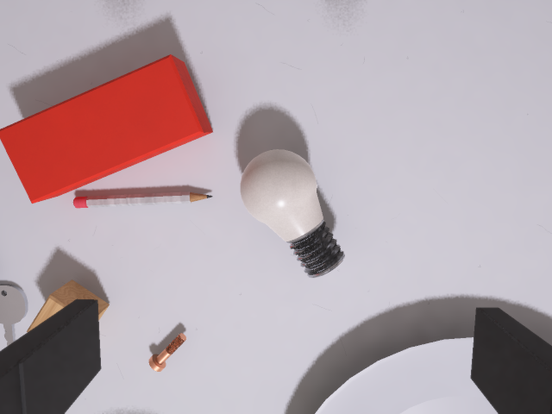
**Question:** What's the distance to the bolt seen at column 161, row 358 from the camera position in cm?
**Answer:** 28.9 cm

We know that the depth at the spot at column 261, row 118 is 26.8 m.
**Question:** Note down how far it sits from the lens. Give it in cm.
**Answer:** About 26.8 cm, going by the photo. Is 26.8 m a typo?

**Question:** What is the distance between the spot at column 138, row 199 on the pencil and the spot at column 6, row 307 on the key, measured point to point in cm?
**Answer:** 11.9 cm

